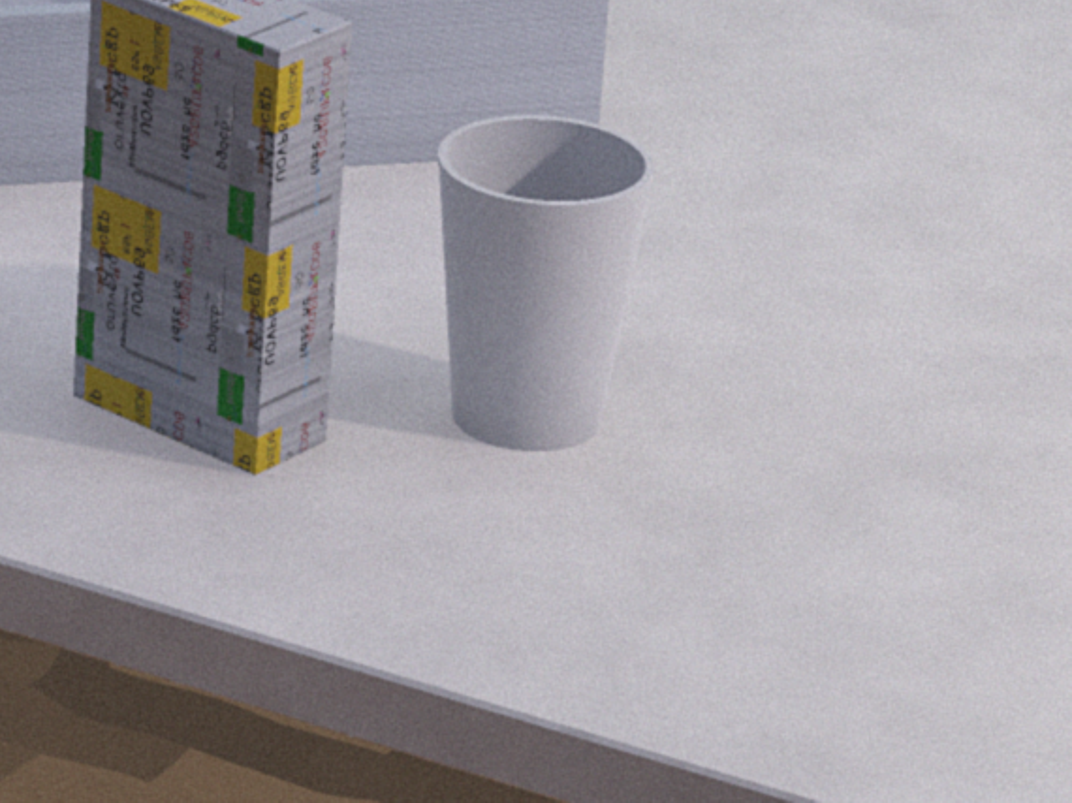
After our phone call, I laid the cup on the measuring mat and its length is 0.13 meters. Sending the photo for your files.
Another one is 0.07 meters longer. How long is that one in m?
It works out to 0.2 meters.

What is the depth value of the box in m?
That's 2.47 meters.

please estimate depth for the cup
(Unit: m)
It's 2.48 meters away.

